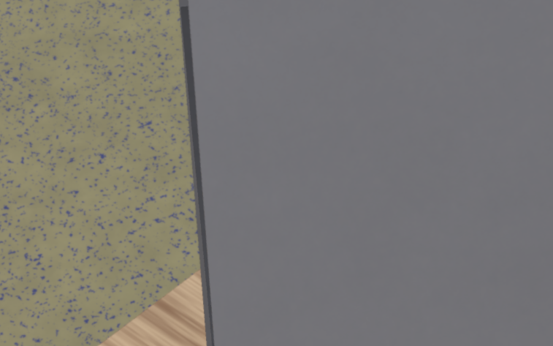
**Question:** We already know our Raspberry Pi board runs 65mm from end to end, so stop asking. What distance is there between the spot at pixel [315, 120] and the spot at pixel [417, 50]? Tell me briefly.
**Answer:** About 37mm, straight-line.

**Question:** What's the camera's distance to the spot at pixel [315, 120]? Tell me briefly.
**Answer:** About 516mm from the camera.

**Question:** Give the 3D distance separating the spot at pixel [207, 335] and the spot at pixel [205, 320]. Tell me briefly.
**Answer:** I get 14mm.

